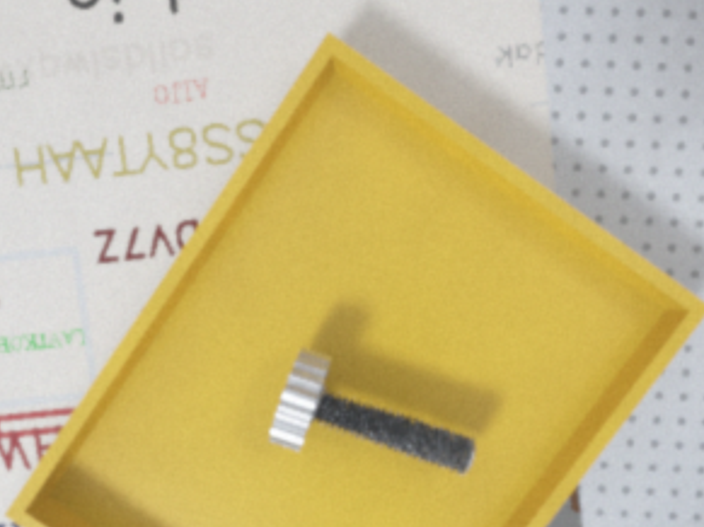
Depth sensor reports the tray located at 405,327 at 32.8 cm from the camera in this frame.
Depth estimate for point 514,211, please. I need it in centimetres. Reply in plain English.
The depth is 32.9 cm.
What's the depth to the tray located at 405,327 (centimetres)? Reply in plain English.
It's 32.8 cm away.
